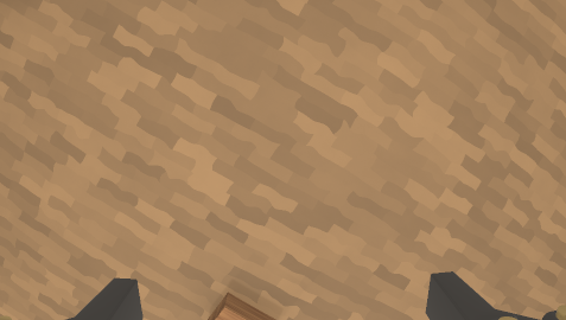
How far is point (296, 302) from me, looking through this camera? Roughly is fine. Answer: Approximately 16 in.
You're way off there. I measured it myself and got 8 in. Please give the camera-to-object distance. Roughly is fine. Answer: 8 in.
